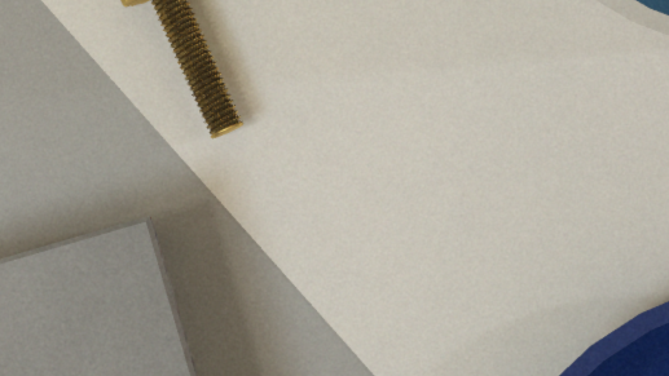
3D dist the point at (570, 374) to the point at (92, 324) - 0.073m.
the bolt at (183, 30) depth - 0.355m.
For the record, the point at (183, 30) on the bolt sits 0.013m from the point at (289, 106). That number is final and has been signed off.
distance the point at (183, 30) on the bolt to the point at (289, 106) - 0.013m.
